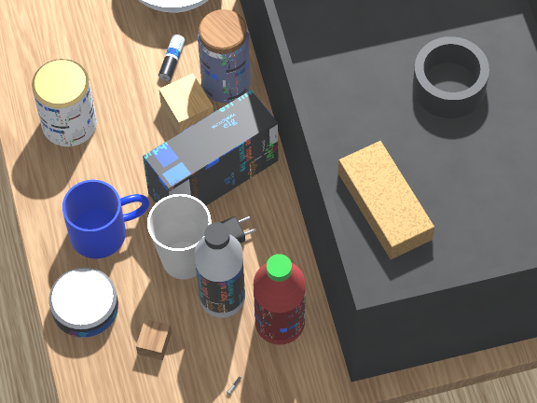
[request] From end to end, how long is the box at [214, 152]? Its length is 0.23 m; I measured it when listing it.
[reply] 0.23 m
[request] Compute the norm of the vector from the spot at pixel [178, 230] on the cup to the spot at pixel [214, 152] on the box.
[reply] Approximately 0.14 m
